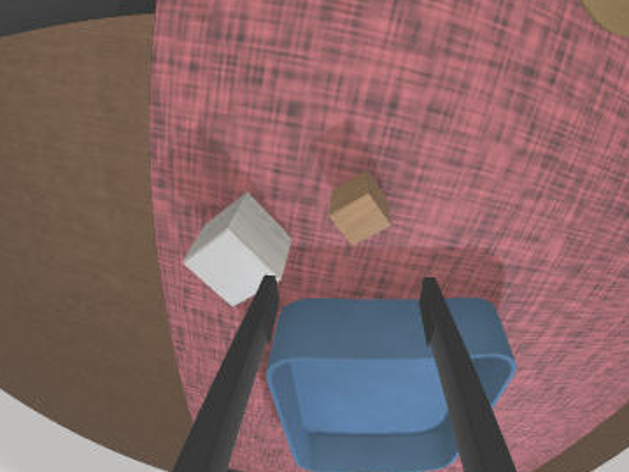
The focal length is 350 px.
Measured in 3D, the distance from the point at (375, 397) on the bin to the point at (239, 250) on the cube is 26 cm.
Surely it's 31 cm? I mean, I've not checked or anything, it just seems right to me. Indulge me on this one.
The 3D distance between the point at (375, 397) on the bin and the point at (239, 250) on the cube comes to 26 cm.
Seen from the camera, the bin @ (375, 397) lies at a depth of 37 cm.
